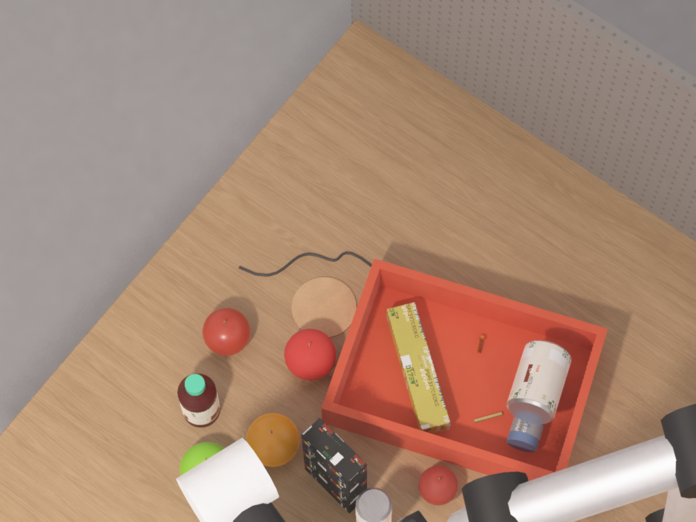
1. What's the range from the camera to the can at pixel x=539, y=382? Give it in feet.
9.3 ft
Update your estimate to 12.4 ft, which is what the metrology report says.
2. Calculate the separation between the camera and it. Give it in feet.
12.4 ft
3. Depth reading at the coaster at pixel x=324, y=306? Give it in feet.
13.2 ft
